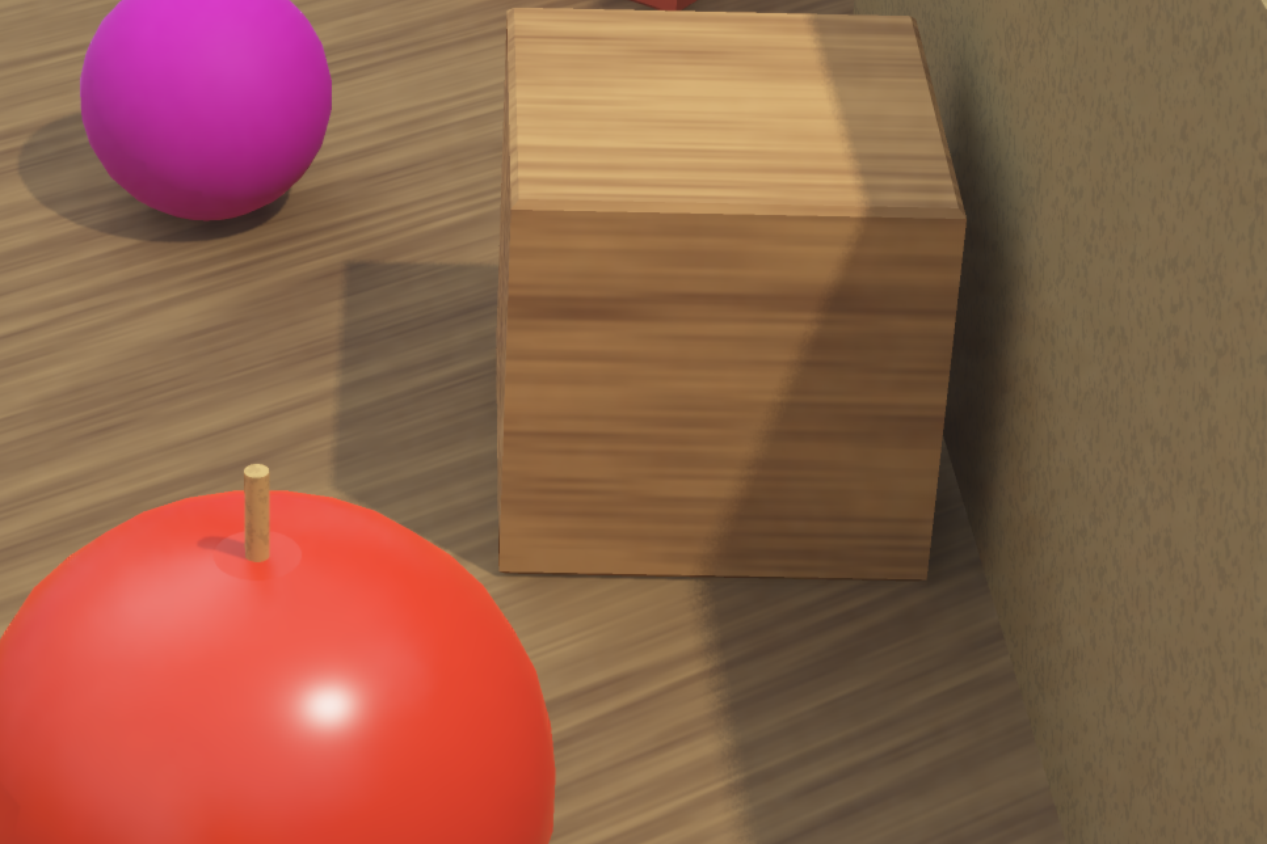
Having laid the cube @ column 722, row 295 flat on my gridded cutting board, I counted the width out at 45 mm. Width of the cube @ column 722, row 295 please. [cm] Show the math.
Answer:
Actual size = 4.5 cm (your figure)
Answer: 4.5 cm
